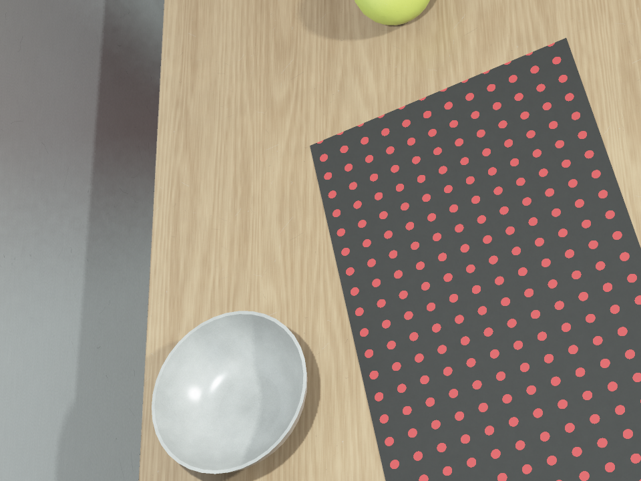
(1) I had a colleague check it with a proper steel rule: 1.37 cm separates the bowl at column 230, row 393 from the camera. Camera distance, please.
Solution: 1.37 cm can't be right. It looks like about 1.37 meters.
